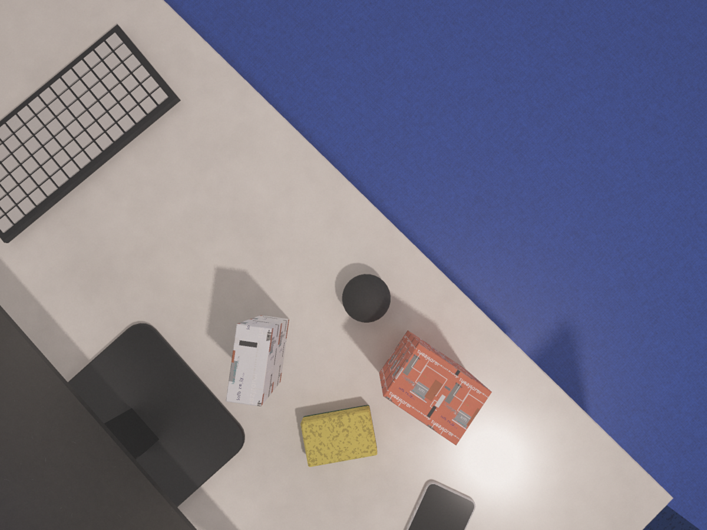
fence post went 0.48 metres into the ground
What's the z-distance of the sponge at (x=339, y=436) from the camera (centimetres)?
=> 81 cm.
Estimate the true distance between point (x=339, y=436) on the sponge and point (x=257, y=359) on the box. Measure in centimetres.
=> 19.1 cm.
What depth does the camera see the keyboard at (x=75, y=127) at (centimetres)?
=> 84.3 cm.
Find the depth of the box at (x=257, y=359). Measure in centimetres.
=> 68.4 cm.
